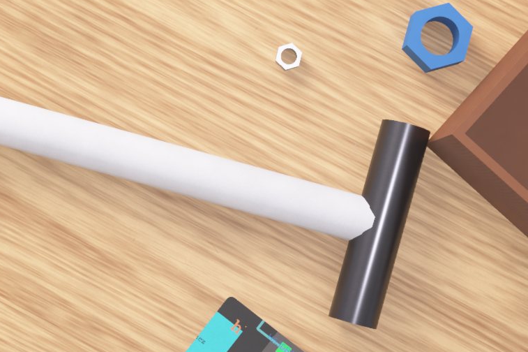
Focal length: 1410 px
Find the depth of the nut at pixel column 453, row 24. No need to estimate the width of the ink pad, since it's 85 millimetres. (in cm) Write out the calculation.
Physical size: about 3.6 cm
Opposite edges: (413, 14), (461, 62)
Size in pixels = sqrt((461 - 413)^2 + (62 - 14)^2) = 68 px
Depth = focal length * physical size / size in pixels = 1410 * 3.6 / 68 = 74.6 cm
